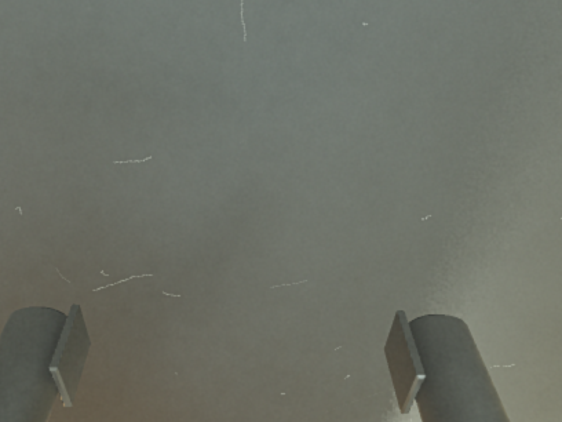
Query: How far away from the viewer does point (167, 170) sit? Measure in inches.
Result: Around 7.9 in.
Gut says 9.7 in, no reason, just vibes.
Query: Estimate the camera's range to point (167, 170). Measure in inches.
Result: Close to 7.9 in.
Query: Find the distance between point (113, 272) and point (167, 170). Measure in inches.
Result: Estimated: 2.7 in.
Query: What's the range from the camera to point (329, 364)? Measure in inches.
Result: Depth: 12.1 in.
